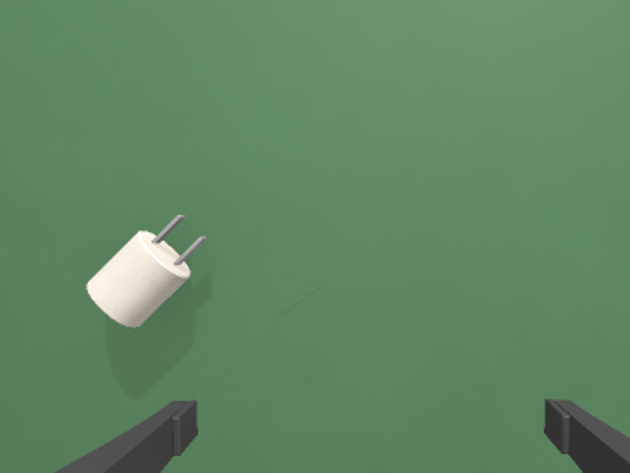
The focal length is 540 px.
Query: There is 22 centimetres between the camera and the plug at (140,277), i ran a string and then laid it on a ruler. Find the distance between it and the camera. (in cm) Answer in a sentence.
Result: The plug at (140,277) has a depth from the camera of 22 cm.
